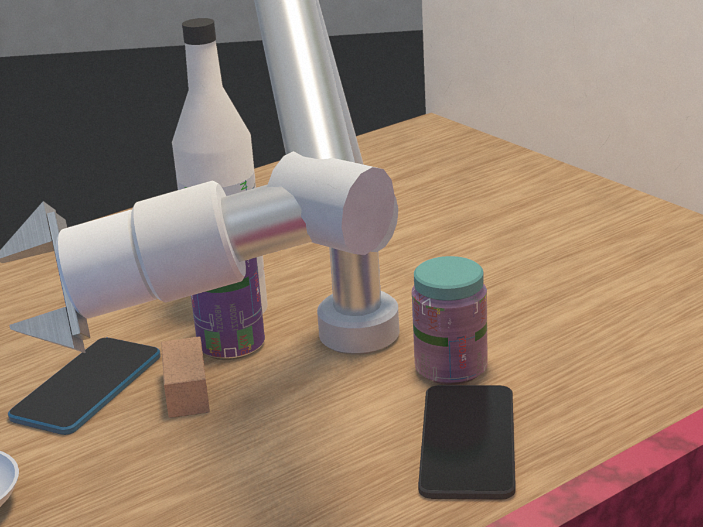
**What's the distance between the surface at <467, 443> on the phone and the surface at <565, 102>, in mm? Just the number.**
647

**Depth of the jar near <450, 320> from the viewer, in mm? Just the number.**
1132

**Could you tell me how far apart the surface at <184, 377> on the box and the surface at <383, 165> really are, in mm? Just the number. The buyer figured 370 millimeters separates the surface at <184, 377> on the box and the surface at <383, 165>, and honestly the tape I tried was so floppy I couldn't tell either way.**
592

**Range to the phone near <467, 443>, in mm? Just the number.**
1069

